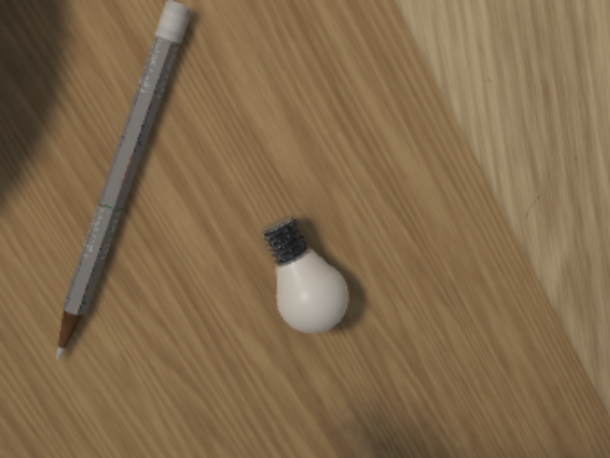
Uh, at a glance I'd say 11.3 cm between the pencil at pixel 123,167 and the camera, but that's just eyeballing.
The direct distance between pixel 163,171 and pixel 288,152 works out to 4 cm.
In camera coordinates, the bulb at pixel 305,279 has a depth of 21.2 cm.
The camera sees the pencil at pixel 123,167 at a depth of 21.9 cm.
